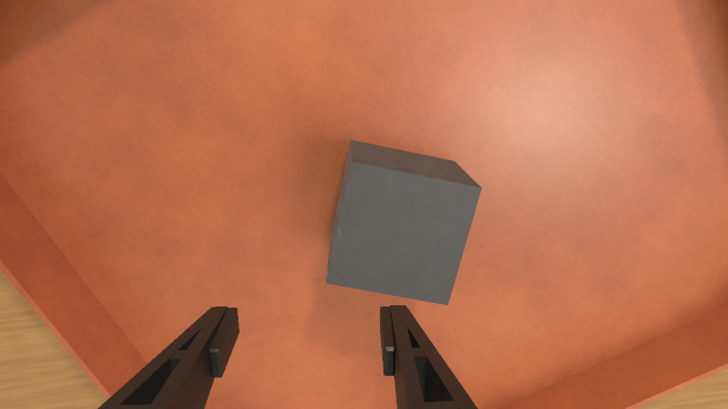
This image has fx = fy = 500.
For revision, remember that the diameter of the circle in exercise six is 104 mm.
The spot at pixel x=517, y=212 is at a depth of 233 mm.
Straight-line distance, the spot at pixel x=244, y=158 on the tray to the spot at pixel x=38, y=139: 89 mm.
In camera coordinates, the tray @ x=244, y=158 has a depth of 222 mm.
